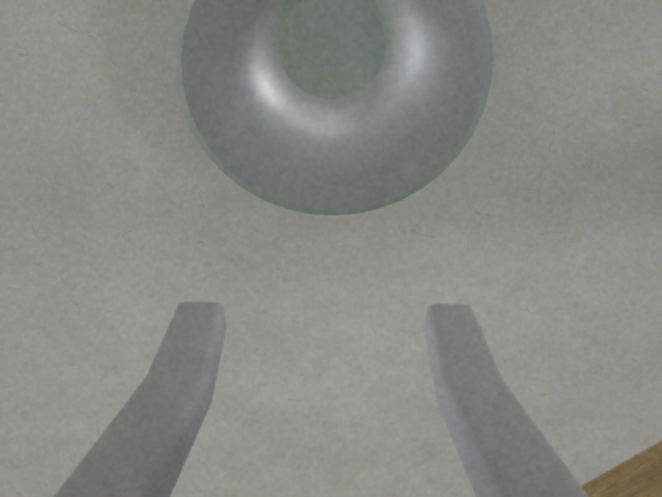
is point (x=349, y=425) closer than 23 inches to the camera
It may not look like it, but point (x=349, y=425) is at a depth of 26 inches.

no

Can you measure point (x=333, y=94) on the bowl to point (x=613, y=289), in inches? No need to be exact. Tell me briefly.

Straight line: 13 inches.

